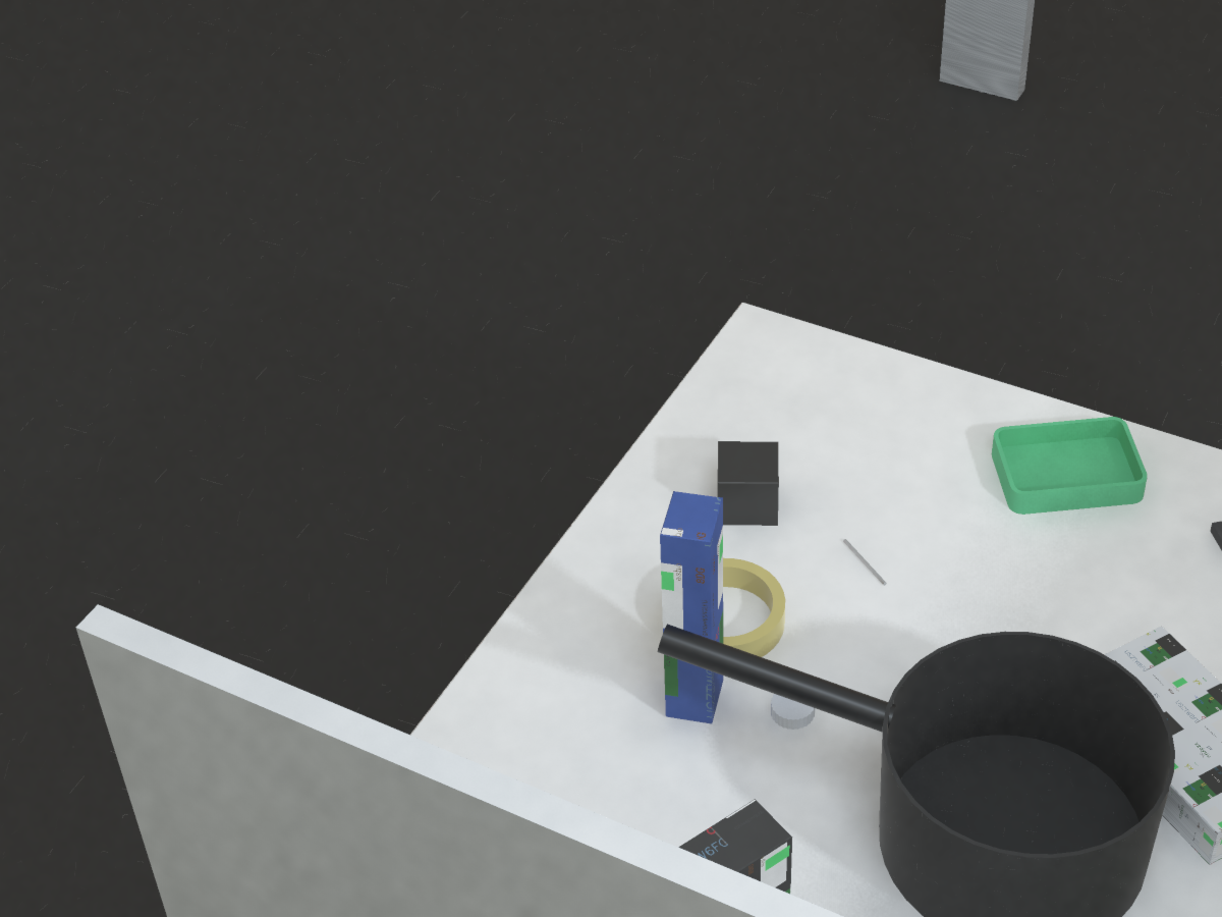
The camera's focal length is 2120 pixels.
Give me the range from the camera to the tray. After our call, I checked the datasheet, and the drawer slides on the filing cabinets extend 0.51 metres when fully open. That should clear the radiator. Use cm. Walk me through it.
Physical size ≈ 12.6 cm
Endpoints: (997, 472), (1140, 458)
Size in the image = √((1140 - 997)² + (472 - 458)²) = 144 px
Depth = focal length · physical size / size in the image = 2120 · 12.6 / 144 = 185.5 cm
